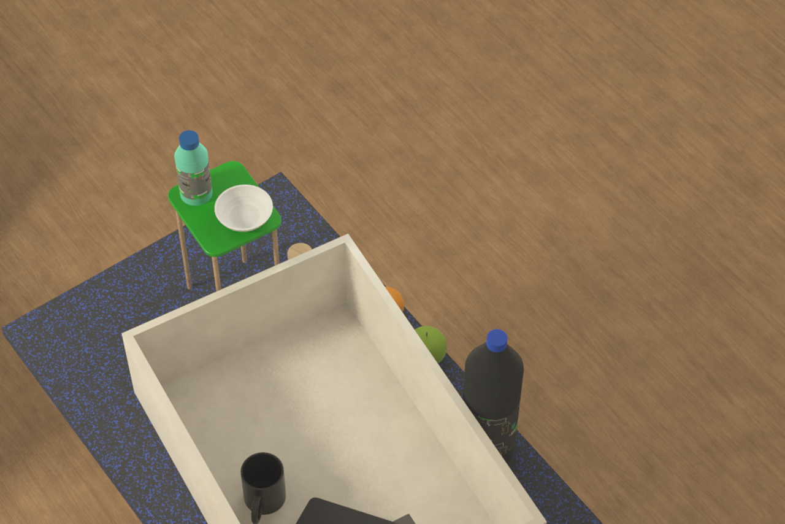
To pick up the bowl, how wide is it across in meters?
Approximately 0.09 metres.
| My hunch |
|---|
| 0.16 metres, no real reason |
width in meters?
I'd estimate 0.09 metres.
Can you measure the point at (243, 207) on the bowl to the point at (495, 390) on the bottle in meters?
I'd say 0.5 metres.
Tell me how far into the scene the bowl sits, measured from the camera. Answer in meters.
Close to 2.73 metres.
